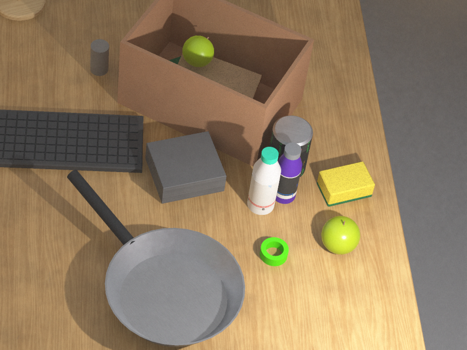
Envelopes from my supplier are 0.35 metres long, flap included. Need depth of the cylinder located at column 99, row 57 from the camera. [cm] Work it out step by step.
Physical size ≈ 3.4 cm
Endpoints: (90, 57), (108, 57)
Size in the image = 108 - 90 = 18 px
Focal length ≈ 1410 px
Depth = focal length * physical size / size in the image = 1410 * 3.4 / 18 = 266.3 cm
